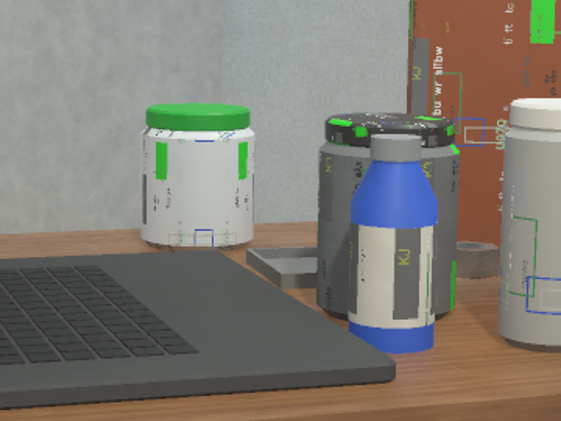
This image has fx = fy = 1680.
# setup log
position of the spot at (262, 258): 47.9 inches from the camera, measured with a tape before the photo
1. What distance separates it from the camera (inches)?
47.9 inches.
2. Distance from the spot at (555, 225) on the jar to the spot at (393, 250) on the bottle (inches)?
3.7 inches.
